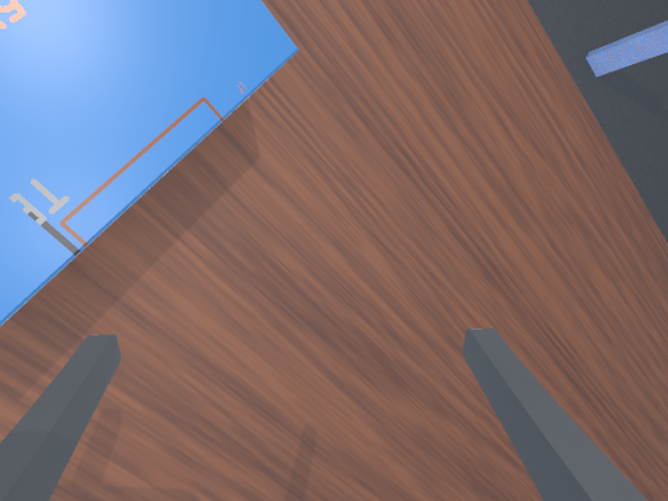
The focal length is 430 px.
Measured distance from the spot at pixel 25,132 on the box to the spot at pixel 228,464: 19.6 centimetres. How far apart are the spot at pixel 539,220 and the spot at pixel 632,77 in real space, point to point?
239.4 centimetres
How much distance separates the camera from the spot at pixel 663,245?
It's 50.4 centimetres away.
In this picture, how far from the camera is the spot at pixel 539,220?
39 centimetres.
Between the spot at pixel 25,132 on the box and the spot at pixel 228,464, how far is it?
It's 19.6 centimetres.
